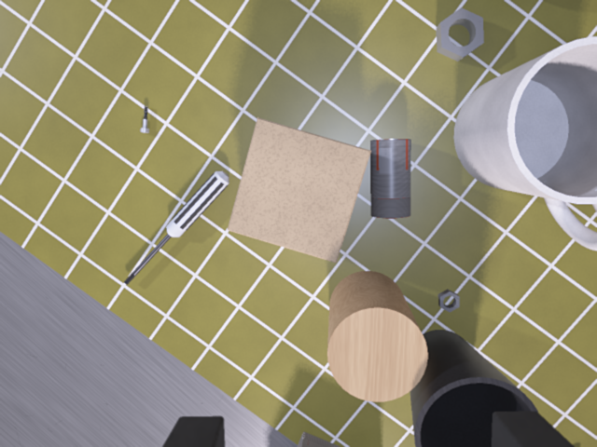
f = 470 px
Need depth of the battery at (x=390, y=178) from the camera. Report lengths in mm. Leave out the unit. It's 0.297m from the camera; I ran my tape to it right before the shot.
297
